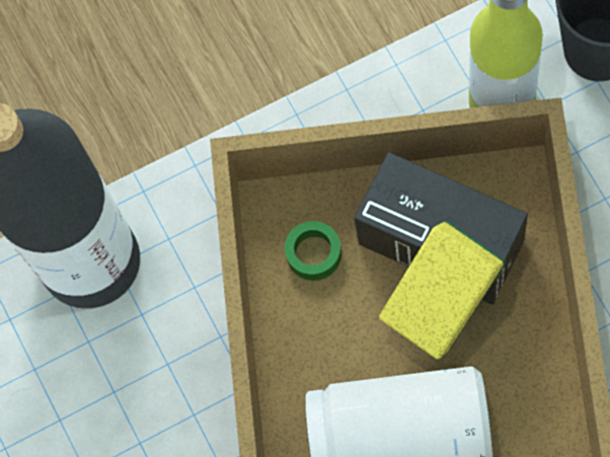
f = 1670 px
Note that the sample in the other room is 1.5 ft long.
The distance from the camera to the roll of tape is 4.8 ft.
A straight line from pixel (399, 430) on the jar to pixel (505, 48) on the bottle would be 1 ft long.
